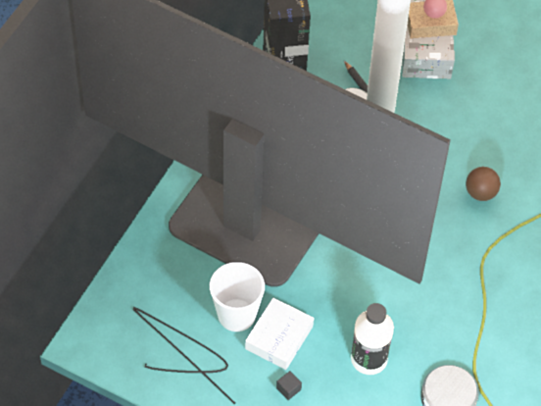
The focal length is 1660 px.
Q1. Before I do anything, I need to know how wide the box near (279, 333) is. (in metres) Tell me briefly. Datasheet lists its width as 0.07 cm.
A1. I think there's been a mix-up: it looks like 0.07 m, not 0.07 cm.

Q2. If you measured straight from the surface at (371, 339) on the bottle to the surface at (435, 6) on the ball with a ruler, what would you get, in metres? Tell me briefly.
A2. It's about 0.64 m.

